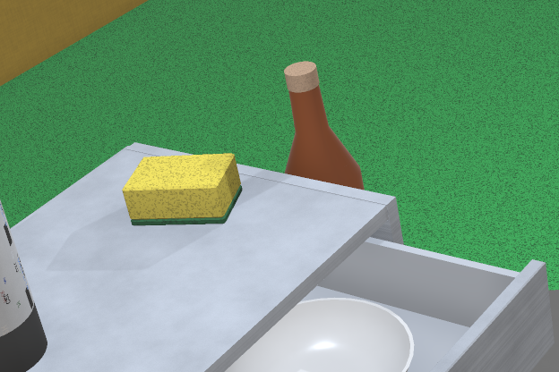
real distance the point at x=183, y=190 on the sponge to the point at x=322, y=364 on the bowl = 19.5 cm
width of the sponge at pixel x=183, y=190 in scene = 6.5 cm
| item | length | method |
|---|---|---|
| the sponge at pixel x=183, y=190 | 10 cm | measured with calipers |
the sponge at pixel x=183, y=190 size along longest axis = 10 cm
